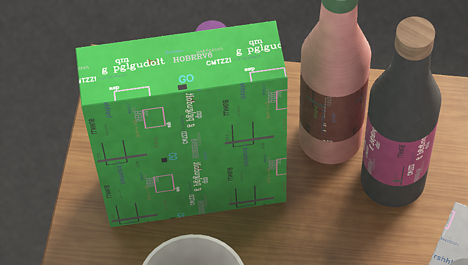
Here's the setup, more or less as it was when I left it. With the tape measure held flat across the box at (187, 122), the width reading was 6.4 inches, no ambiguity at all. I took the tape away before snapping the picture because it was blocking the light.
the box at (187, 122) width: 6.4 inches
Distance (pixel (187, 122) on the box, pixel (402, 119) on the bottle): 7 inches
